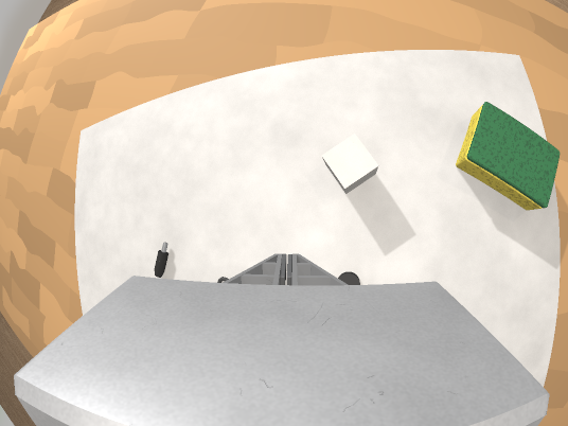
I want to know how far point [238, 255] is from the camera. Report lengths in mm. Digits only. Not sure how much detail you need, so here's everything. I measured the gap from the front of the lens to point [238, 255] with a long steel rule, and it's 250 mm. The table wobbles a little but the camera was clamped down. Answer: 250
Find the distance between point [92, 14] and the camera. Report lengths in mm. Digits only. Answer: 370
